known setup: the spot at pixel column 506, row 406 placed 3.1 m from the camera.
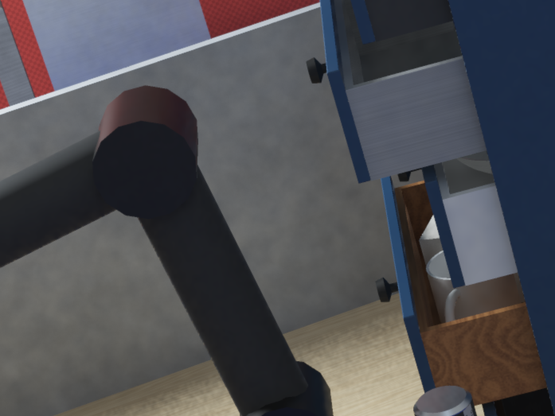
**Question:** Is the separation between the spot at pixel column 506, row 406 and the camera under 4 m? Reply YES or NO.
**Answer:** YES

